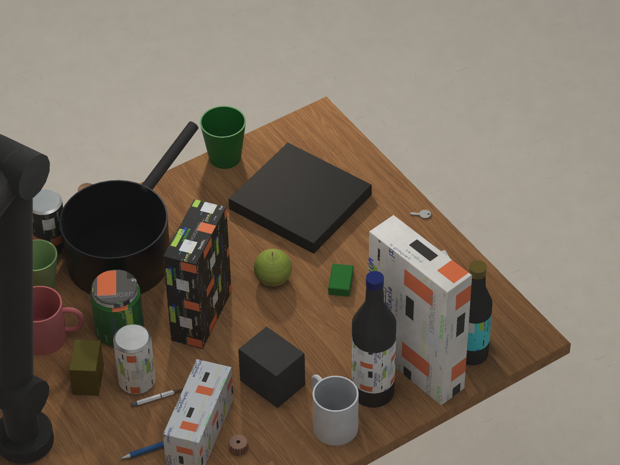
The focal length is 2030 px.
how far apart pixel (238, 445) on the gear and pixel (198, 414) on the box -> 0.1 m
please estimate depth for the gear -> 3.51 m
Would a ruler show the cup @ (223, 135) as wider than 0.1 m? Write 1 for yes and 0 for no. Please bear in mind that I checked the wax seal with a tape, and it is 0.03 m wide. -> 0
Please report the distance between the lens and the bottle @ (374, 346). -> 3.46 m
